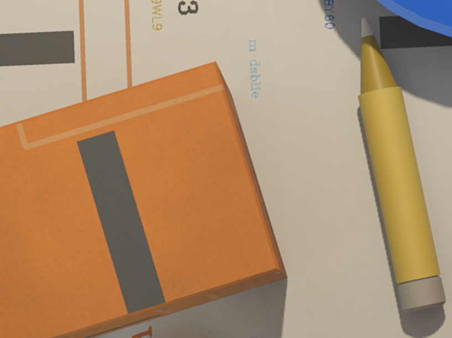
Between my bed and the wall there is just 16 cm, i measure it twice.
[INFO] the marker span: 9.6 cm
